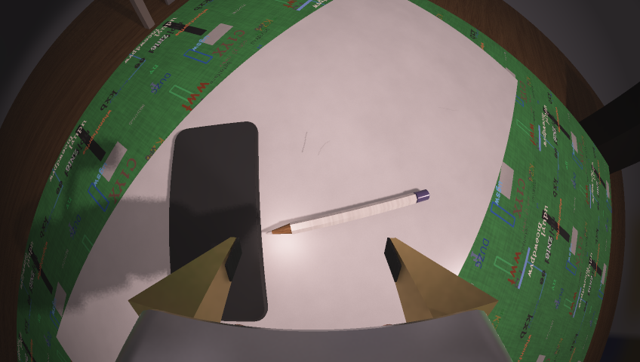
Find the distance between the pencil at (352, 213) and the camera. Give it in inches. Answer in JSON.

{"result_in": 6.8}

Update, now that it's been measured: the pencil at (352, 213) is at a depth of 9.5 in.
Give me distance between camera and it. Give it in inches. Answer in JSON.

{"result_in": 9.5}

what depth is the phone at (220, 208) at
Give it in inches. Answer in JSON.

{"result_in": 9.1}

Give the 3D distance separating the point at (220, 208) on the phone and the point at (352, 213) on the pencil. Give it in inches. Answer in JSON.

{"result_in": 5.4}

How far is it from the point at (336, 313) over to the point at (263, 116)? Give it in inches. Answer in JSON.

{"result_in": 9.5}

